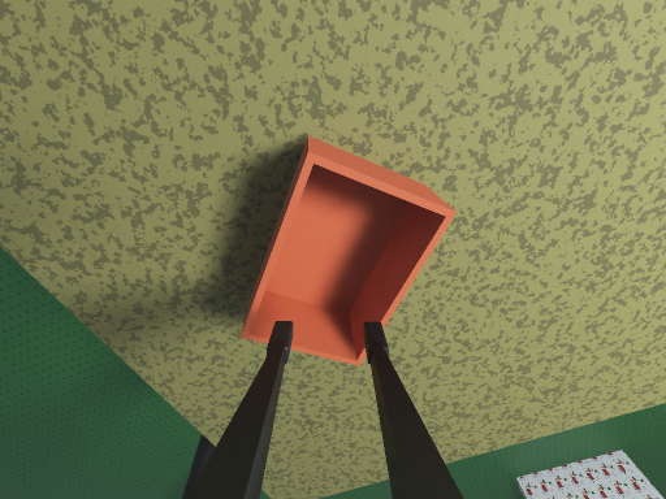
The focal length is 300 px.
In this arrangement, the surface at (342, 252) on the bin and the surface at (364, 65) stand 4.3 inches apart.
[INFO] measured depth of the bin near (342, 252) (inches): 8.1
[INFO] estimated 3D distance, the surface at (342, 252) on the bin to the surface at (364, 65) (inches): 4.3
